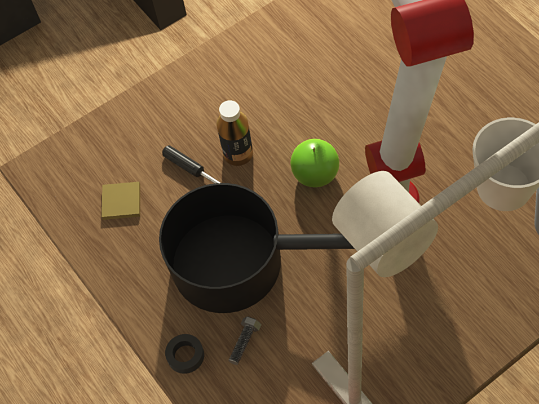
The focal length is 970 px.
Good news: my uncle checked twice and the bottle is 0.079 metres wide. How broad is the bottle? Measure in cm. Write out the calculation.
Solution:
Physical size = 7.9 cm, as given
Answer: 7.9 cm
